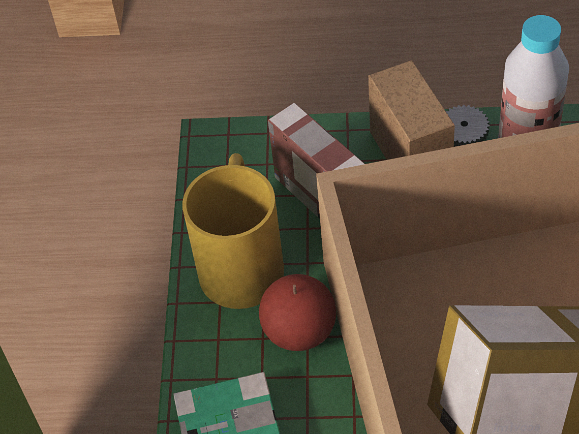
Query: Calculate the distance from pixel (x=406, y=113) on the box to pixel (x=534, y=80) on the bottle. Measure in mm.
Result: Around 107 millimeters.
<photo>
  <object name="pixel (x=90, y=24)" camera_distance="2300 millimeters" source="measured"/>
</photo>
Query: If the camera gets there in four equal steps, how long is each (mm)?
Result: 575 millimeters.
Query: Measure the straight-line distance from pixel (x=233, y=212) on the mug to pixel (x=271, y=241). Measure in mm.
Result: Around 68 millimeters.
